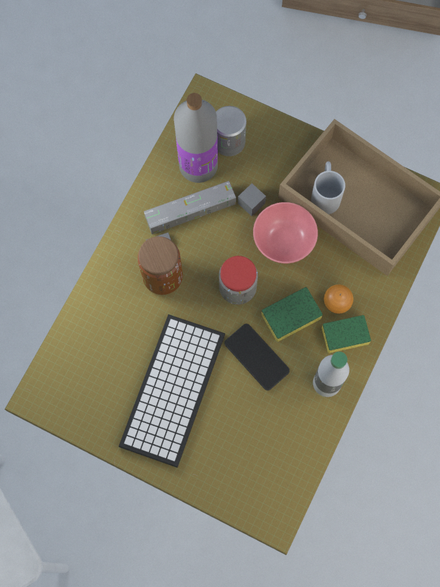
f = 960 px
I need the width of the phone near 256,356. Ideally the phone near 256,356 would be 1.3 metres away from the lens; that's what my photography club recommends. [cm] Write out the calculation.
Depth ≈ 205.2 cm
Edge pixels: (245, 367), (268, 346)
Span in the image = sqrt((268 - 245)^2 + (367 - 346)^2) = 31 px
Physical span = depth * span in the image / focal length = 205.2 * 31 / 960 = 6.6 cm
